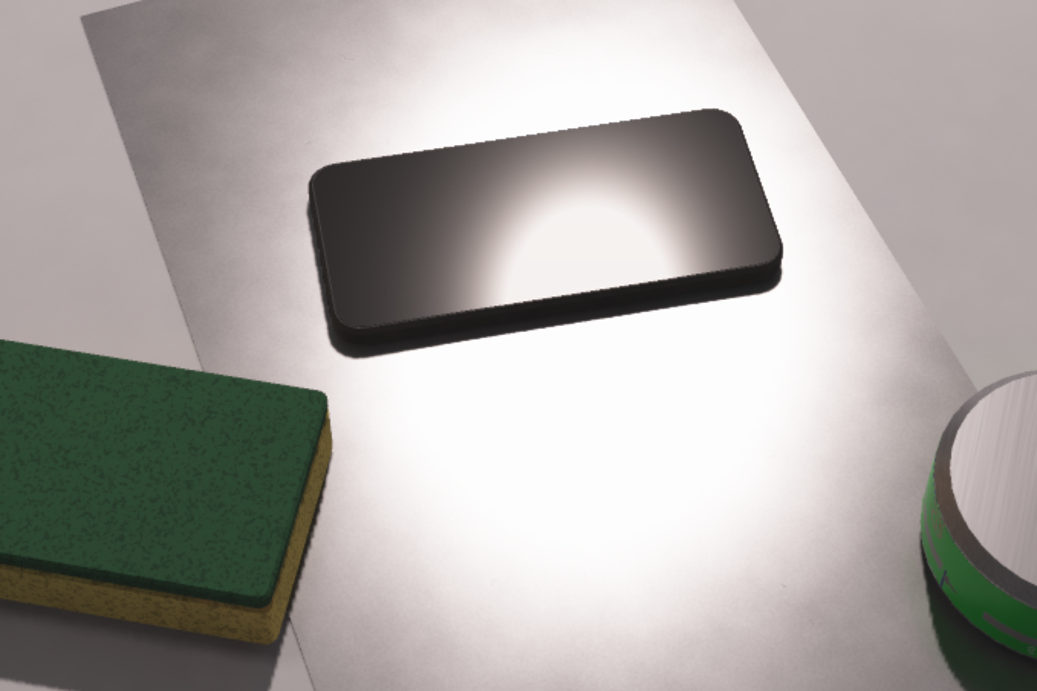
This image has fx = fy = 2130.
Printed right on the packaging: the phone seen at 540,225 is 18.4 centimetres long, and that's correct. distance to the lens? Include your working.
Real span ≈ 18.4 cm (as stated)
Edges: (320, 258), (762, 187)
Apparent span = √((762 - 320)² + (258 - 187)²) = 448 px
Depth = focal length × real span / apparent span = 2130 × 18.4 / 448 = 87.5 cm
